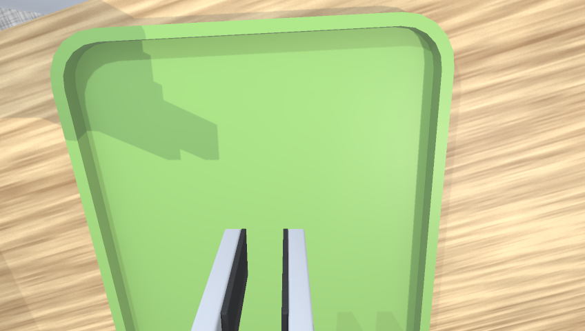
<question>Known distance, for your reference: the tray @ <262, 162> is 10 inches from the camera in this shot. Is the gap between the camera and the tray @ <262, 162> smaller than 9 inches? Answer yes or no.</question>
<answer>No.</answer>
